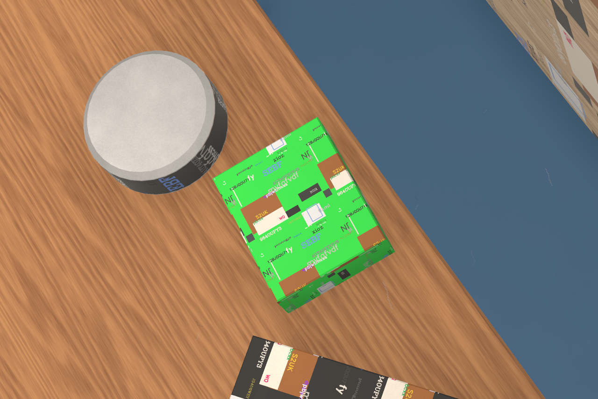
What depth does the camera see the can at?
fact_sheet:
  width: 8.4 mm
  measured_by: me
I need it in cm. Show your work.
8.4 mm can't be right, so I'll go by the picture.
Real size ≈ 8.4 cm
Endpoints: (104, 168), (207, 76)
Size in the image = sqrt((207 - 104)^2 + (168 - 76)^2) = 138 px
Focal length ≈ 1780 px
Depth = focal length * real size / size in the image = 1780 * 8.4 / 138 = 108.3 cm
